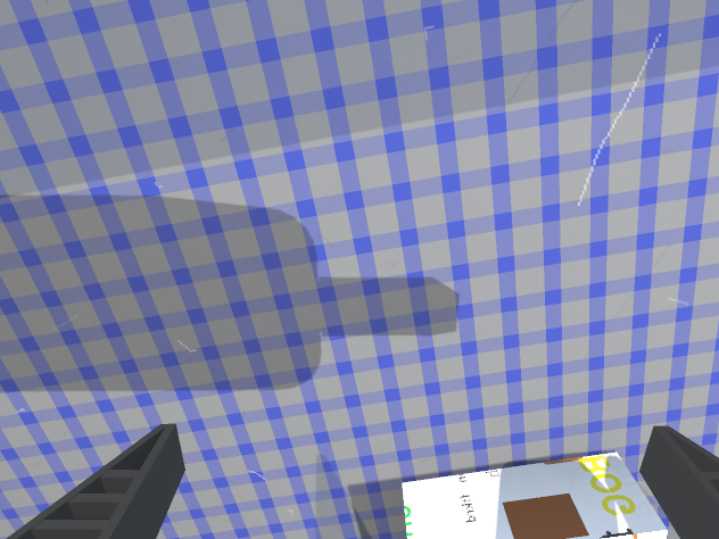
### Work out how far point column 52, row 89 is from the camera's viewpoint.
It's roughly 13 cm from the lens.

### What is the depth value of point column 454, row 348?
16.1 cm, roughly.

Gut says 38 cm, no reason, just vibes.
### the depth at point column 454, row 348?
Around 16.1 cm.

